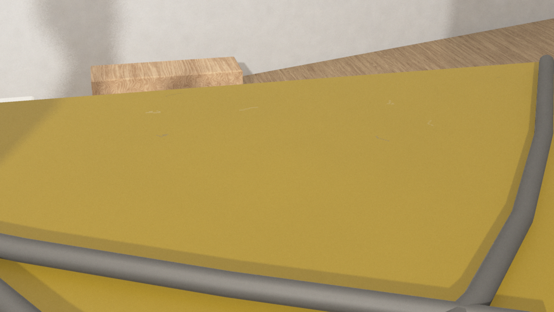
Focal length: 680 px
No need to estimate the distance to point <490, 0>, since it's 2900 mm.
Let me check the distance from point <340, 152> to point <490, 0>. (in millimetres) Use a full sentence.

A string stretched from point <340, 152> to point <490, 0> would measure 2917 mm.

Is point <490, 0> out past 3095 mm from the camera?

no

